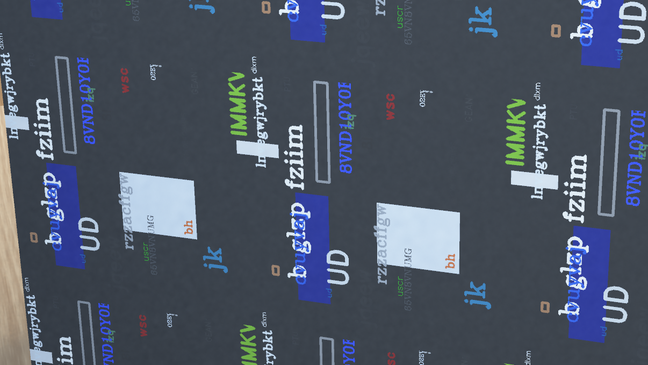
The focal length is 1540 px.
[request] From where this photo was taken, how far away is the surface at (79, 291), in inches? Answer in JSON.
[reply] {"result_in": 13.8}
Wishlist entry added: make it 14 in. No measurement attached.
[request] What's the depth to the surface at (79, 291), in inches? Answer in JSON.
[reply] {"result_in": 13.8}
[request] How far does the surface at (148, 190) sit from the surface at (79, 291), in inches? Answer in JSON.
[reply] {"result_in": 1.3}
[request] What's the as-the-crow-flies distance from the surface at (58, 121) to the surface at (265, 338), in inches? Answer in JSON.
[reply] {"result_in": 2.6}
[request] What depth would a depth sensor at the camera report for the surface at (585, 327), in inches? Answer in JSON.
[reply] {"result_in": 12.3}
